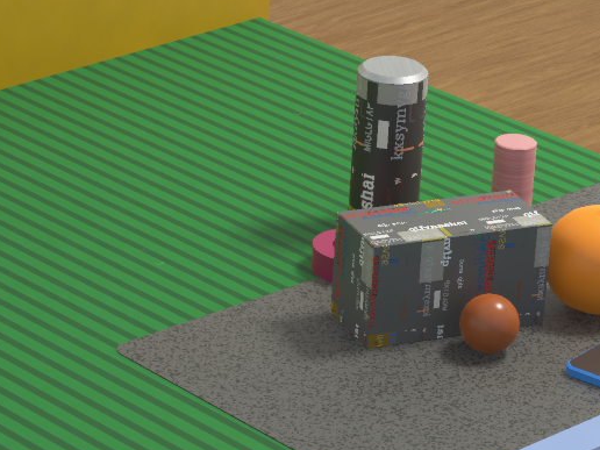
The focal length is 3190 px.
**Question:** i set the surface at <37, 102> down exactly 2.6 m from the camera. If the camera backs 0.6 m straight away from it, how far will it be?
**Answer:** That comes to 3.2 m.

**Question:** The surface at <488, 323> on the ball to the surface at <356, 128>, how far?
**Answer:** I get 0.24 m.

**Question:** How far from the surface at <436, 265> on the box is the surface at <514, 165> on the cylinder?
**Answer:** I get 0.22 m.

